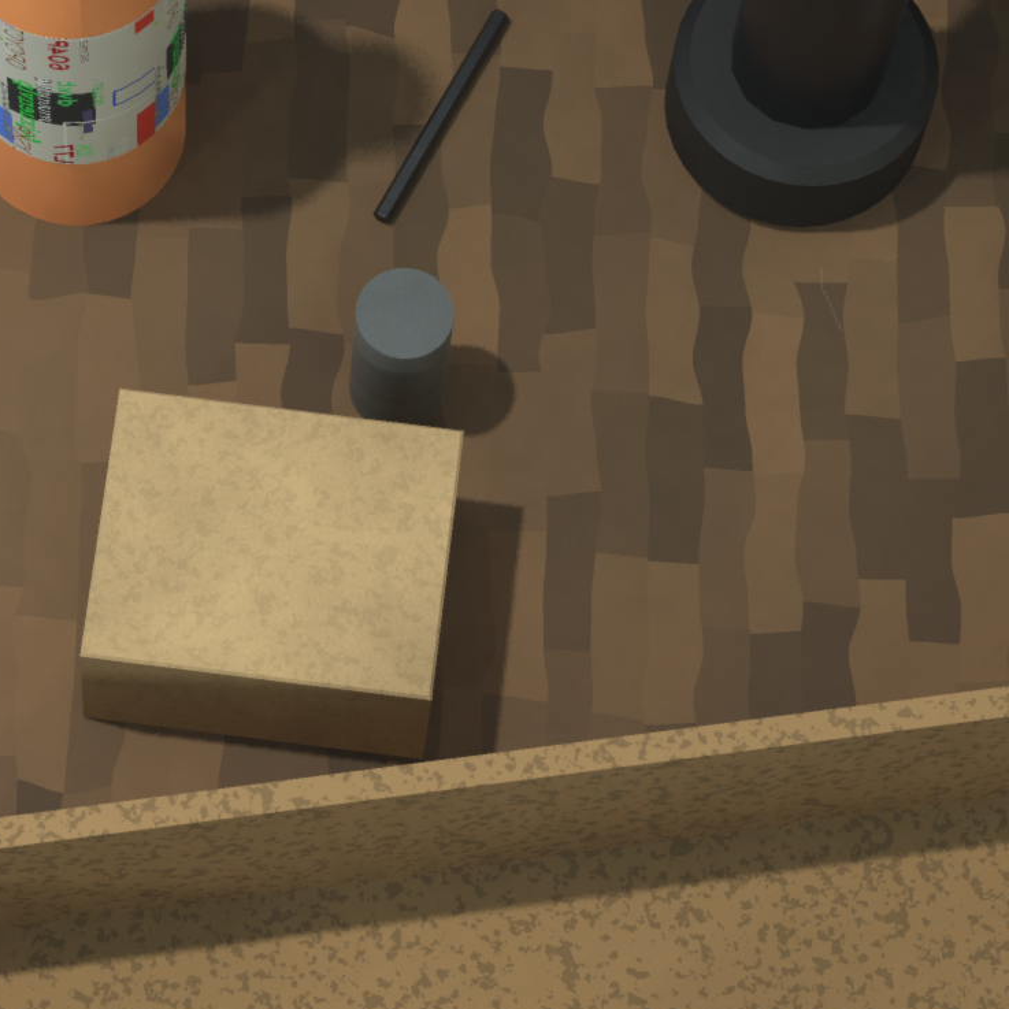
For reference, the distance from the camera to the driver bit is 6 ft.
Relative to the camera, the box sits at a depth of 6 ft.
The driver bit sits 6 ft from the camera.
